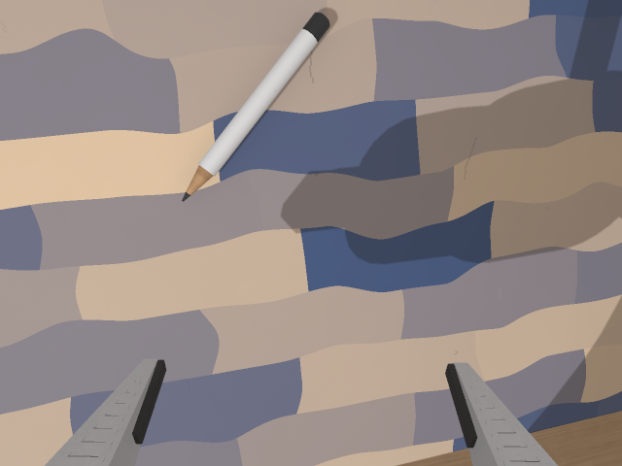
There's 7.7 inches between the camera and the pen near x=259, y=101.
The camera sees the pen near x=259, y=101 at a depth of 7.7 inches.
